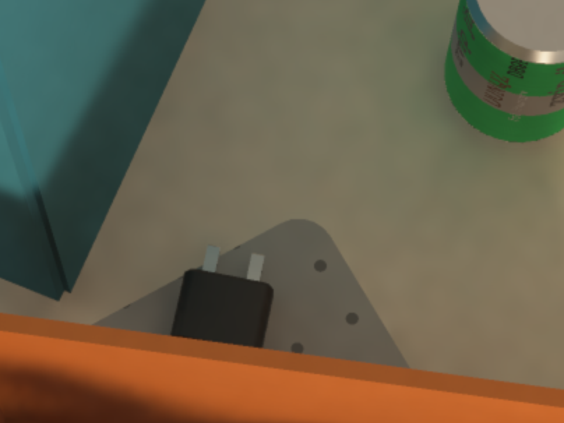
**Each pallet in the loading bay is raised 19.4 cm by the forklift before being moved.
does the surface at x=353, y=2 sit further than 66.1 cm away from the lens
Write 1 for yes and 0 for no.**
1

